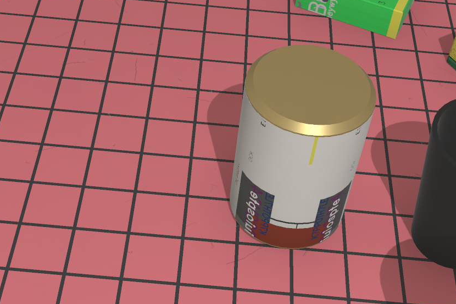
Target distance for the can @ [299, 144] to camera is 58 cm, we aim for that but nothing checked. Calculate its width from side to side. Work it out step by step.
Distance from the camera ~ 46.8 cm
Edges: (238, 128), (357, 164)
Apparent span = sqrt((357 - 238)**2 + (164 - 128)**2) = 124 px
Focal length ~ 810 px
Real span = distance from the camera * apparent span / focal length = 46.8 * 124 / 810 = 7.2 cm
